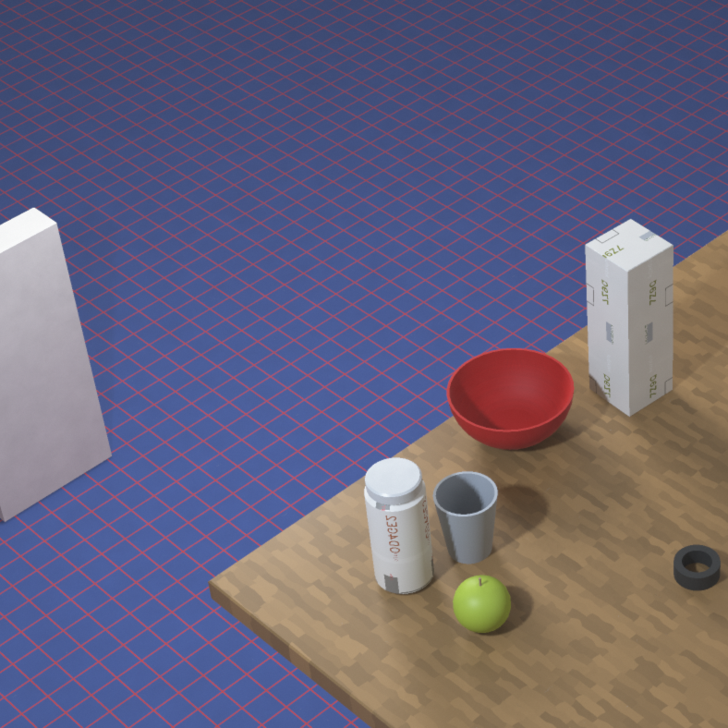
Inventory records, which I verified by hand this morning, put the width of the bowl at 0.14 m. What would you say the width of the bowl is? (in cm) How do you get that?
Real span = 14.0 cm, as given
So the width is 14.0 cm.
